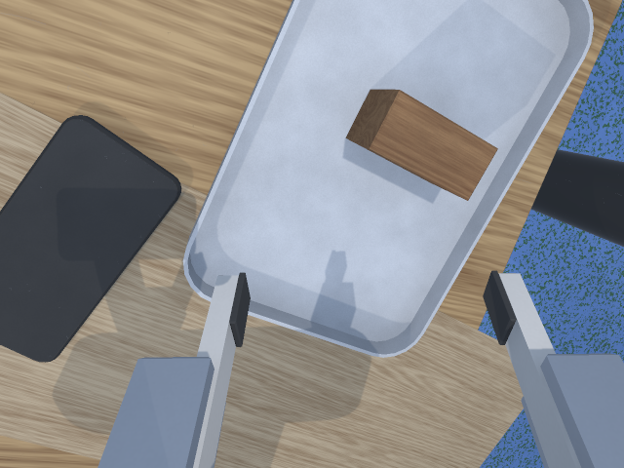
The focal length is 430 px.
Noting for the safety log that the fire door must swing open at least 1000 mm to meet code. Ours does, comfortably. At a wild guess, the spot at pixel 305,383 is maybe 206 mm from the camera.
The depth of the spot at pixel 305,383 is 328 mm.
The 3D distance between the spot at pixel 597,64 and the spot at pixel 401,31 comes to 1009 mm.
